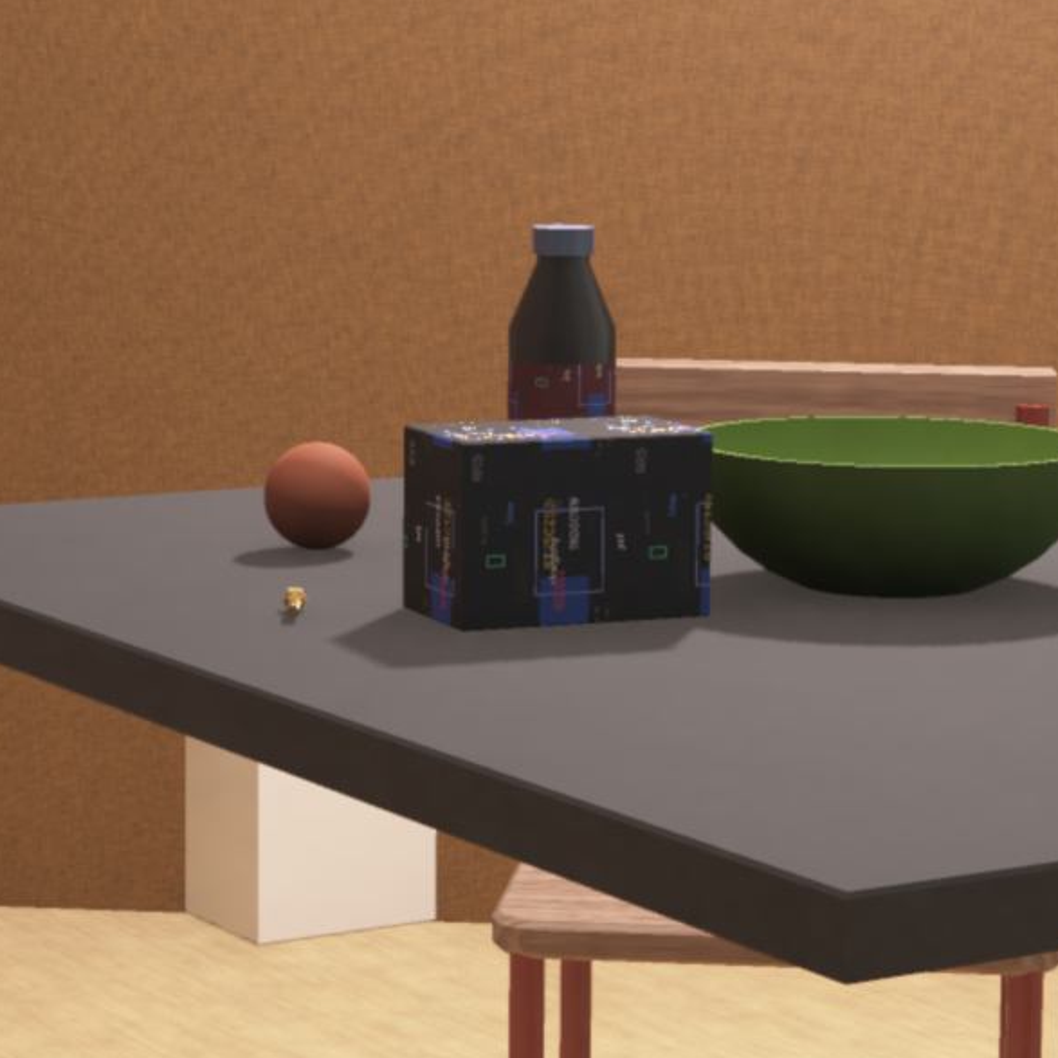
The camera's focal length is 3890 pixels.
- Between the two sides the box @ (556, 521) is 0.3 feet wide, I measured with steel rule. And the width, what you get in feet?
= 0.3
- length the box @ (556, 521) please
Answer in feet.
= 0.4
